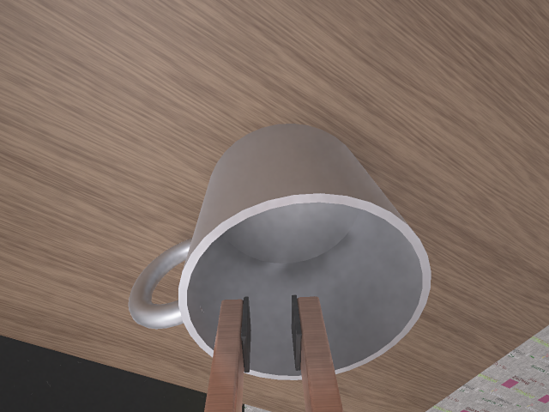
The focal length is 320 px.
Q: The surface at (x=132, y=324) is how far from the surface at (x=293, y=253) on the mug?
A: That's roughly 0.13 meters.
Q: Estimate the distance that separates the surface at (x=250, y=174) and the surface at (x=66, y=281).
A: About 0.166 meters.
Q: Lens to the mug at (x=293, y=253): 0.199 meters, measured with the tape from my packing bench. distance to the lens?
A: It's 0.199 meters, as stated.
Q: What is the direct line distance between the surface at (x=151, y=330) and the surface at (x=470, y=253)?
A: 0.231 meters
